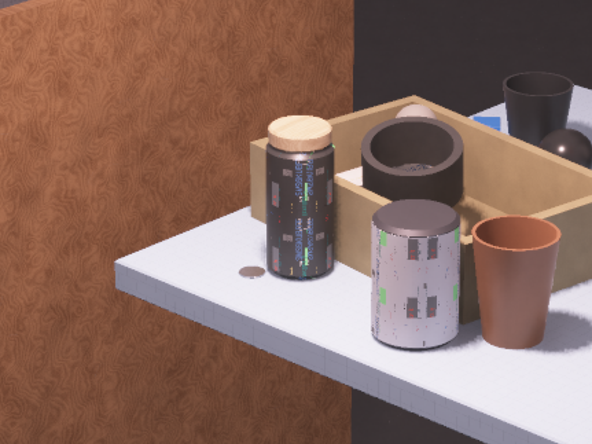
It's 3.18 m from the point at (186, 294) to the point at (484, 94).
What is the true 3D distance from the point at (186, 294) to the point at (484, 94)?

3.18 m

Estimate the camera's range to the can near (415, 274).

2.13 m

